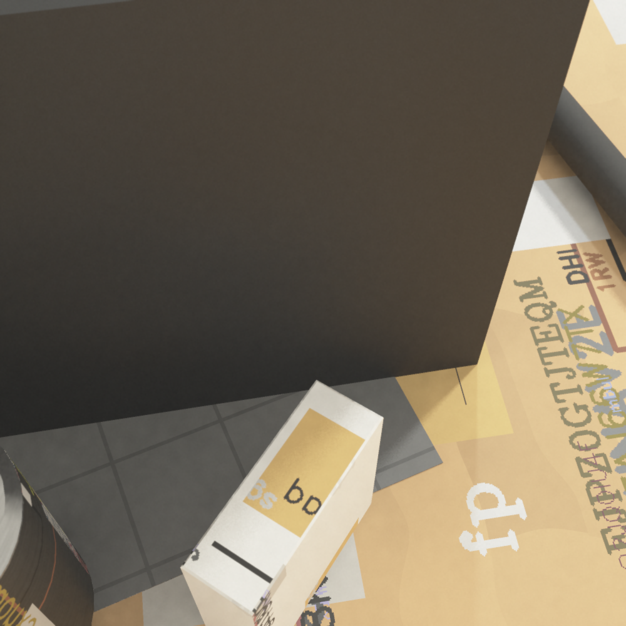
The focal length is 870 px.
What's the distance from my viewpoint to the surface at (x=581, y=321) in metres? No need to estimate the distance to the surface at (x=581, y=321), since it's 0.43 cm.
Roughly 0.426 m. The 0.43 cm figure must have the wrong number or unit.

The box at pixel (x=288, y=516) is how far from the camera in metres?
~0.285 m

